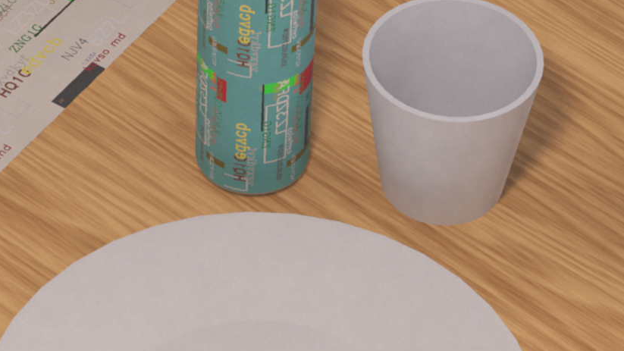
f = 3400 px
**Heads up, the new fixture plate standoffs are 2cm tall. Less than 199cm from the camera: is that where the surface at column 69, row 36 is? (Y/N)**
Y

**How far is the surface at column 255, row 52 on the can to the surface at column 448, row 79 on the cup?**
Looks like 12cm.

